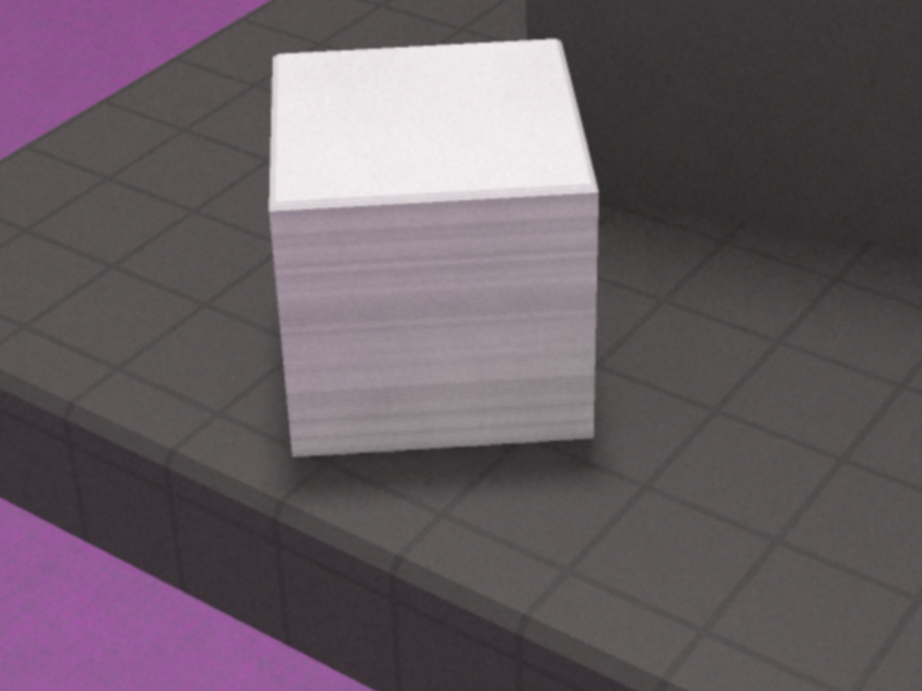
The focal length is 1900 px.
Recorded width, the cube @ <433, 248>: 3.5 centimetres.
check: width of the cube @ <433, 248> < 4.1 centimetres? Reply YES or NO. YES
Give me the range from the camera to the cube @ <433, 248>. approx. 20.6 centimetres
